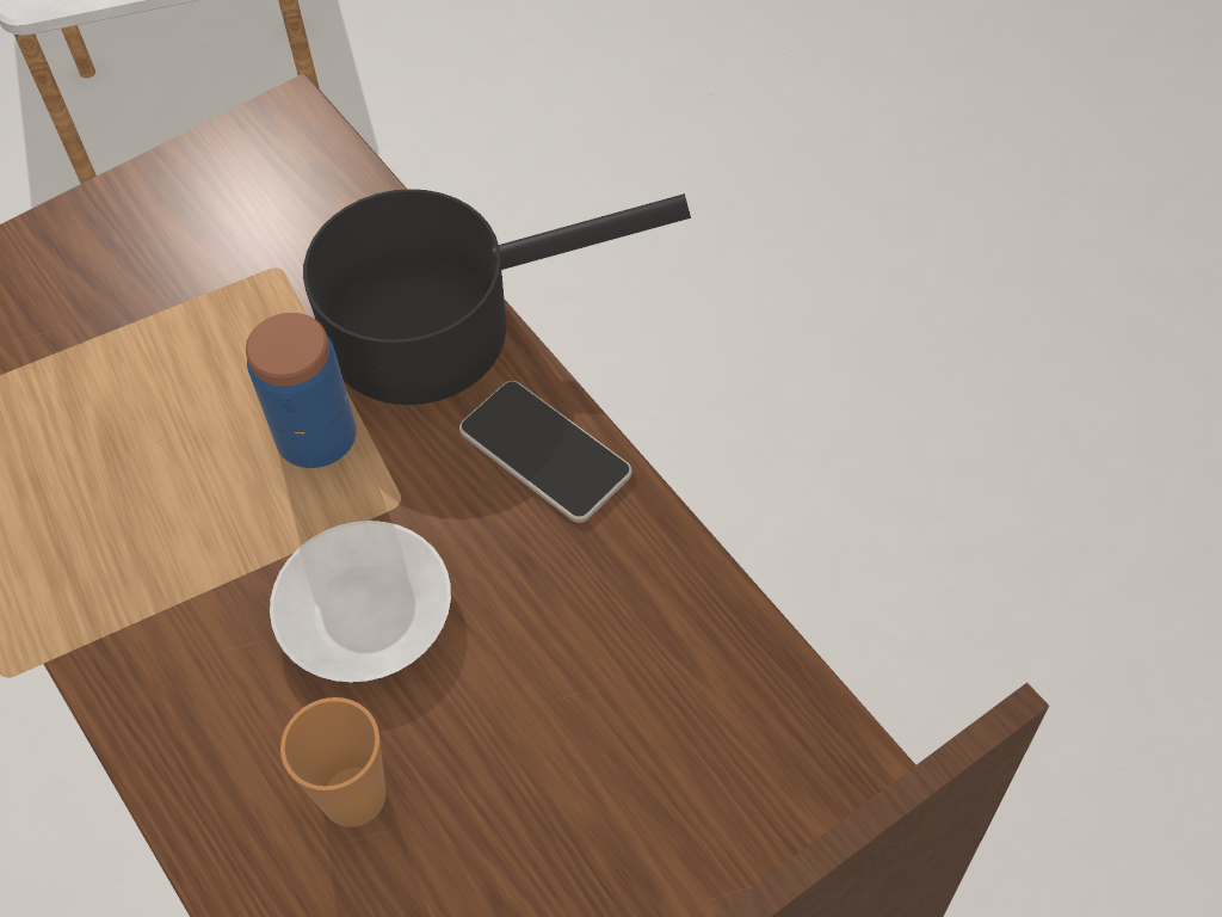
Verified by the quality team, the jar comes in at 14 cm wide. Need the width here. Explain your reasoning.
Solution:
Real size = 14.0 cm (as stated)
Answer: 14.0 cm
